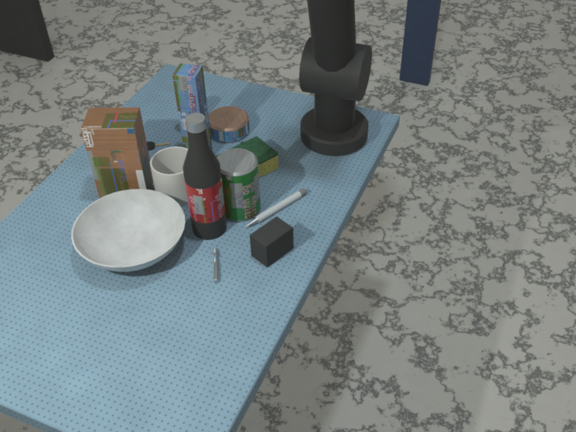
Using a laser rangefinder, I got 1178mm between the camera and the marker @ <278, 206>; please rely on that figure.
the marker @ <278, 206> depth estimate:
1178mm.
